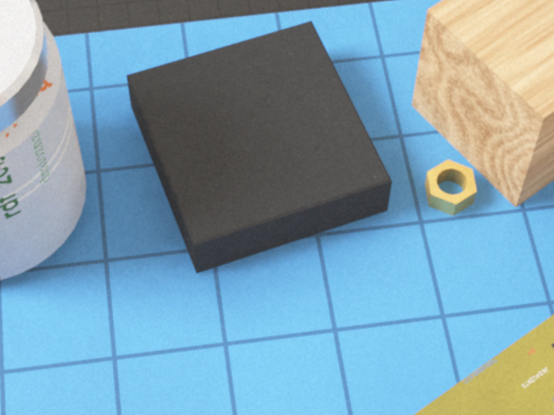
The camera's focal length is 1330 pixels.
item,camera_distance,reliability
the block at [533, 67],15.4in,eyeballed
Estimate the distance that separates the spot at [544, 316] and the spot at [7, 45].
7.8in

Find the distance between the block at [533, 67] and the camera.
17in

